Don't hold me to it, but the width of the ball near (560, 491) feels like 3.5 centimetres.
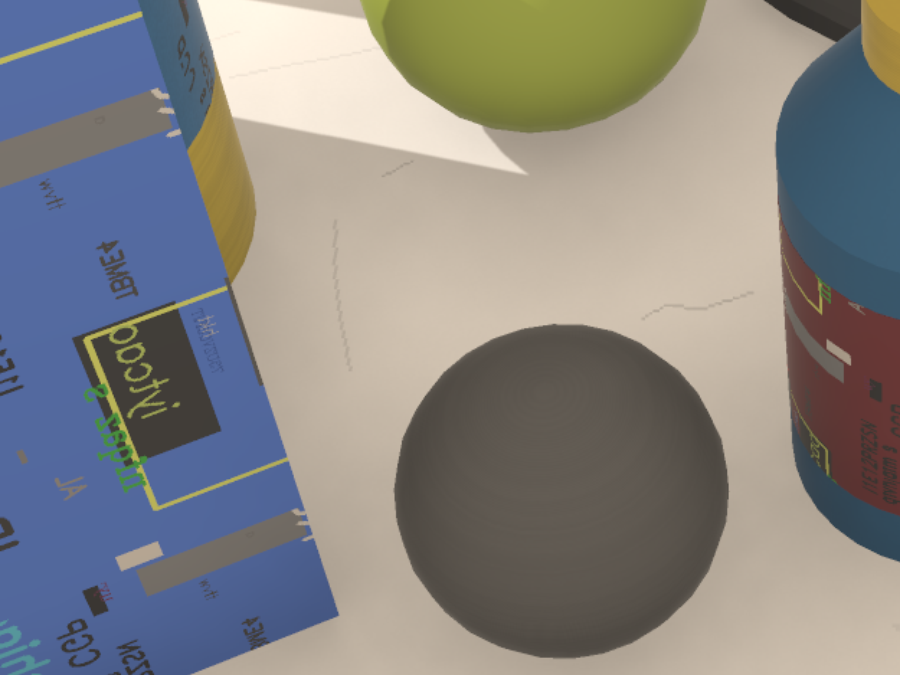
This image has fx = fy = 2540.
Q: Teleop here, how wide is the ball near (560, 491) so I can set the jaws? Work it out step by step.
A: Depth ≈ 42.3 cm
Endpoints: (395, 491), (727, 491)
Span in pixels = 727 - 395 = 332 px
Real span = depth × span in pixels / focal length = 42.3 × 332 / 2540 = 5.5 cm
